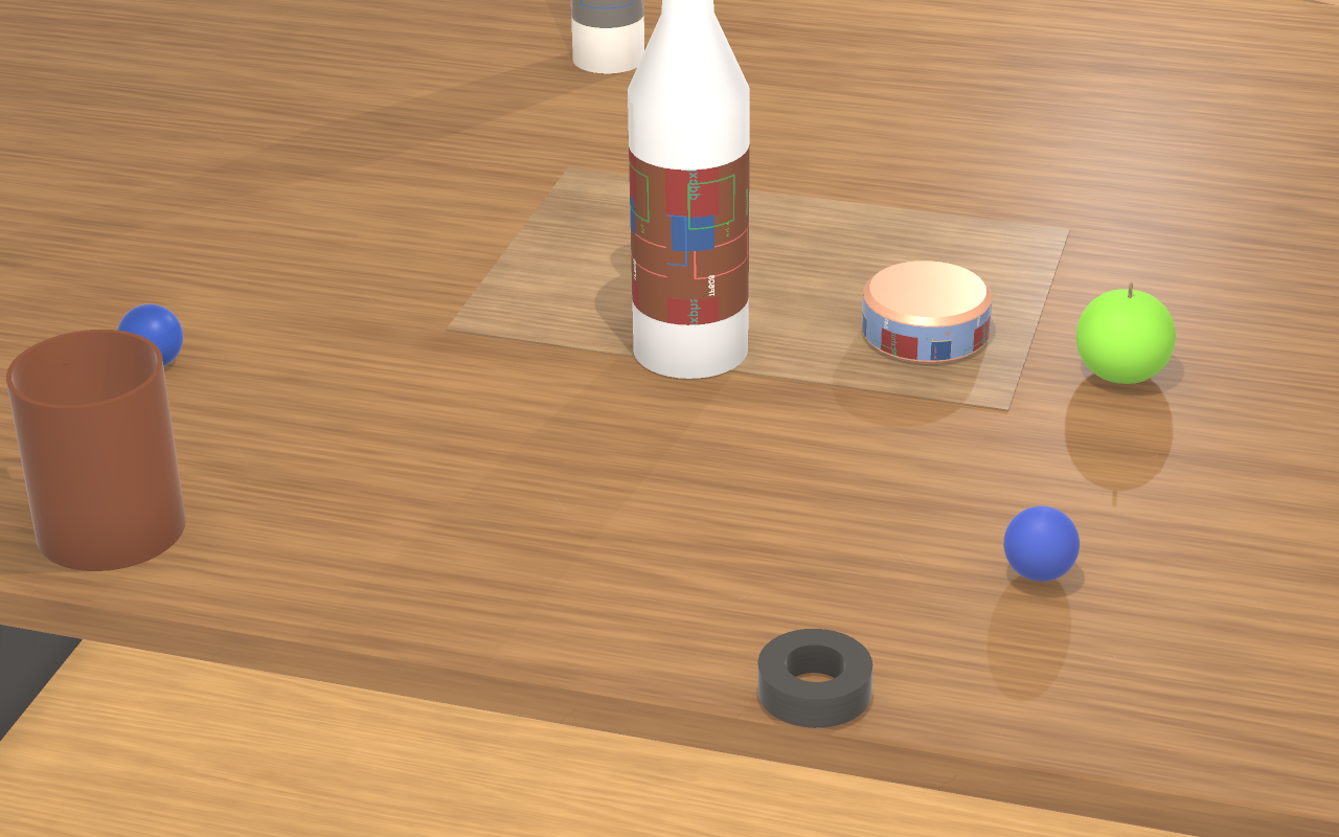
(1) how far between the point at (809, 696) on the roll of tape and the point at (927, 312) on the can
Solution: 0.38 m
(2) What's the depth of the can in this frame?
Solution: 1.55 m
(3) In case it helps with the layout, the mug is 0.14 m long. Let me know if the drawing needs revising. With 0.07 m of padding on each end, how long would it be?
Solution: 0.28 m
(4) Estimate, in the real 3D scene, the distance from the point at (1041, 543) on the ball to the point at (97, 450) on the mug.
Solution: 0.53 m
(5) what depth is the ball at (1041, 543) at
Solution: 1.33 m
